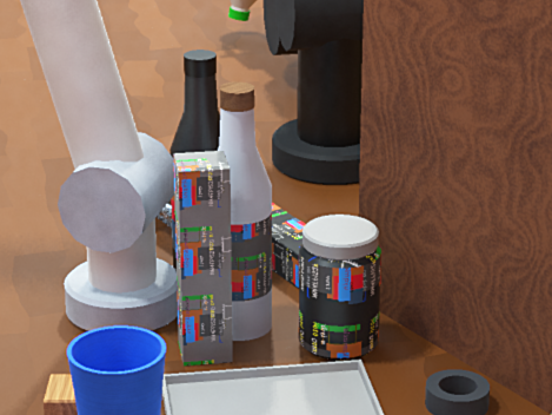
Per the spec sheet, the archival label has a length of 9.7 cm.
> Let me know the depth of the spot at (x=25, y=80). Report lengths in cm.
Approximately 206.8 cm.
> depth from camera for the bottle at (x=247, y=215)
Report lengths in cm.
Approximately 136.7 cm.
